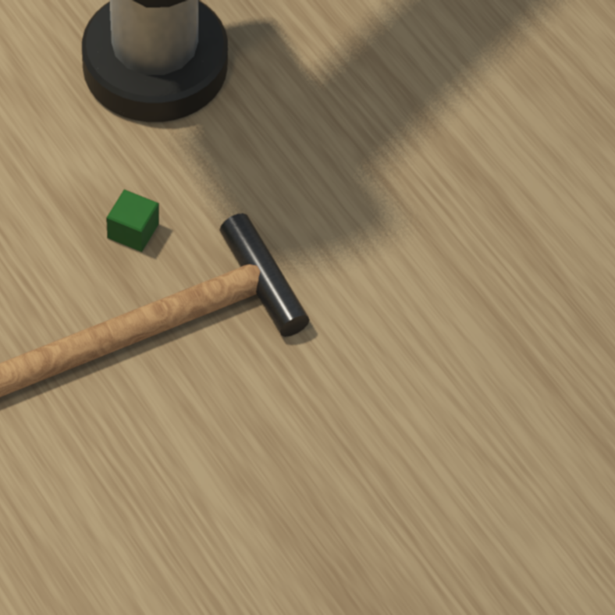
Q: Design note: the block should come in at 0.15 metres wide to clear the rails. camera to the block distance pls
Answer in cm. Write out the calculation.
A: Real span: about 3.9 cm
Opposite edges: (110, 211), (154, 229)
Span in pixels = sqrt((154 - 110)^2 + (229 - 211)^2) = 48 px
Focal length: about 2300 px
Depth = focal length * real span / span in pixels = 2300 * 3.9 / 48 = 186.9 cm
